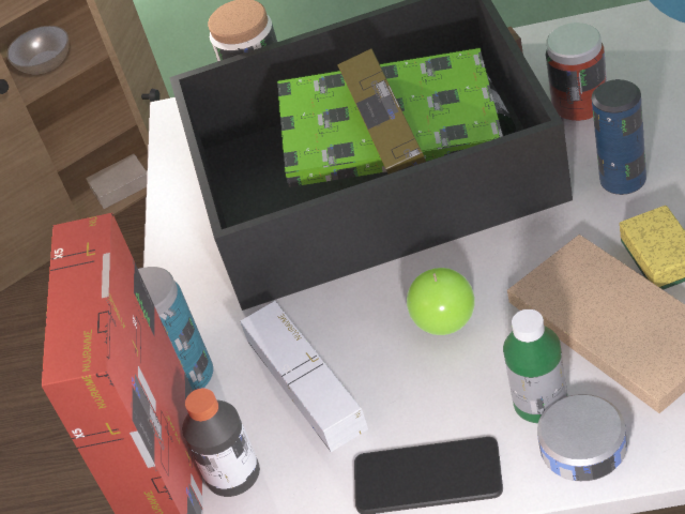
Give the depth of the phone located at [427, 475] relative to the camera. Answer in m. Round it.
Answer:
1.4m.
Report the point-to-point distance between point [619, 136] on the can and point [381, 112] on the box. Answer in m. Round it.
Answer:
0.3m.
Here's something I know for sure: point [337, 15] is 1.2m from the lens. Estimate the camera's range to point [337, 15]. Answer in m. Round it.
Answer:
1.2m.
